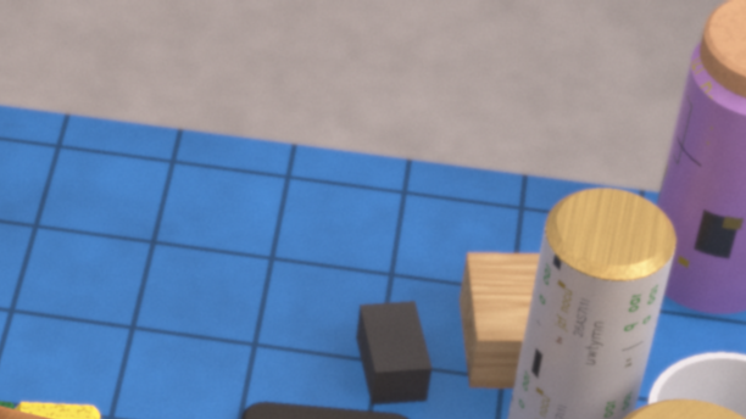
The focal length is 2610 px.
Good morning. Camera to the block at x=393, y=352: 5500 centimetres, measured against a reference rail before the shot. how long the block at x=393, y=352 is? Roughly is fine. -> About 5 centimetres
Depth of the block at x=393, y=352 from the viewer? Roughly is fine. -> Roughly 116 centimetres. The 5500 centimetres figure must have the wrong number or unit.
